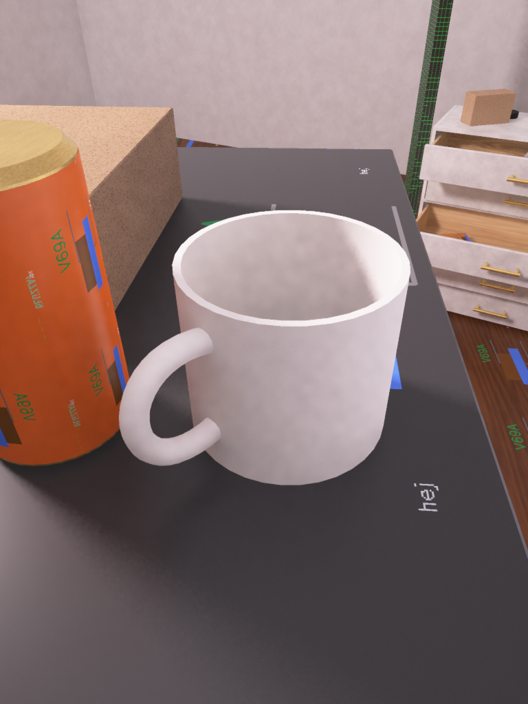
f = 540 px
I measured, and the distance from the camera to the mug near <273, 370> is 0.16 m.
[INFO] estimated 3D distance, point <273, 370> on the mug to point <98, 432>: 0.079 m
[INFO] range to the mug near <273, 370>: 0.16 m
